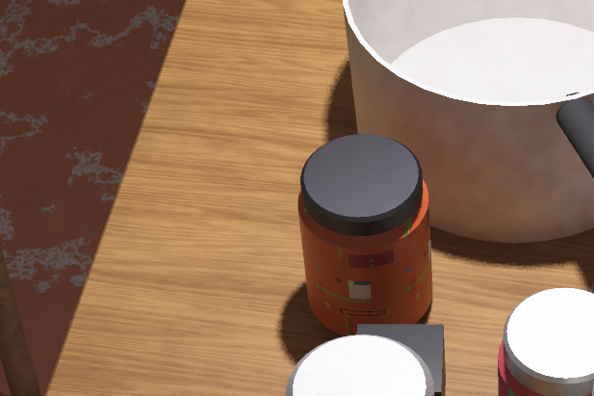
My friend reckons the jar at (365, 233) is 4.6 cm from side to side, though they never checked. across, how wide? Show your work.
Depth ~ 120.7 cm
Opposite edges: (301, 240), (429, 226)
Size in pixels = sqrt((429 - 301)**2 + (240 - 226)**2) = 129 px
Focal length ~ 2210 px
Physical size = depth * size in pixels / focal length = 120.7 * 129 / 2210 = 7.0 cm
